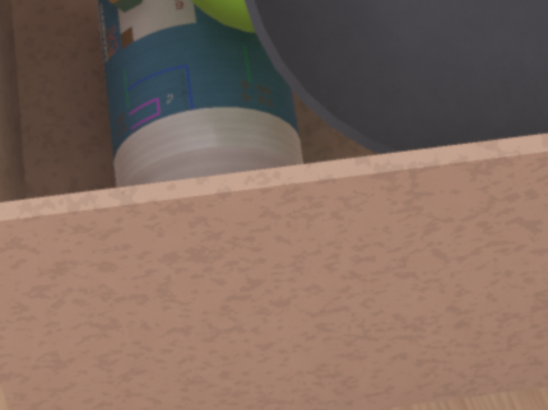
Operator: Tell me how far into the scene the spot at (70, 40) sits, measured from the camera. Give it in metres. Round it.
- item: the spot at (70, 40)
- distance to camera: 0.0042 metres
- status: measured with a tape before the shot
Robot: I think there's been a mix-up: it looks like 0.66 metres, not 0.0042 metres.
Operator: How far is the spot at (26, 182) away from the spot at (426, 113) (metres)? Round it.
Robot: 0.18 metres
